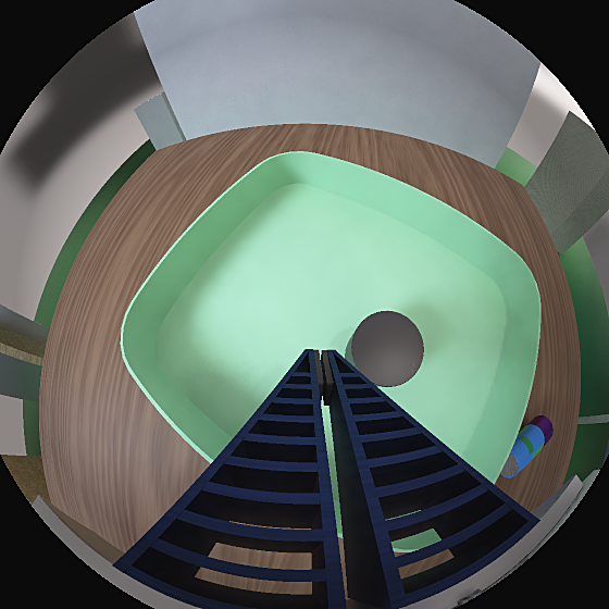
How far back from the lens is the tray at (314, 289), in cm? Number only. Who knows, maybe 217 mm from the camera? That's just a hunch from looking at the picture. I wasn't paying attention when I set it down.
16.4
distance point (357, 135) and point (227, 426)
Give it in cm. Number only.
42
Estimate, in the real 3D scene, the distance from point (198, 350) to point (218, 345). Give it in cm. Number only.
1.9
